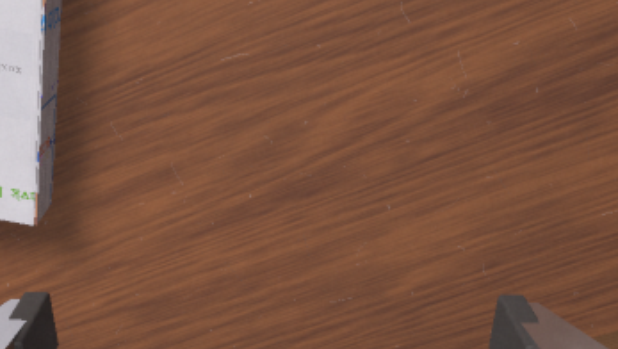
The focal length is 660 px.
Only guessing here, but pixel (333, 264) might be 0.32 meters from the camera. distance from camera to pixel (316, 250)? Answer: roughly 0.36 meters
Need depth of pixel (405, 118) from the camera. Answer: roughly 0.332 meters
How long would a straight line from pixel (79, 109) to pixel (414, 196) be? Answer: roughly 0.176 meters
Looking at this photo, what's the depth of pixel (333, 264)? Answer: roughly 0.364 meters
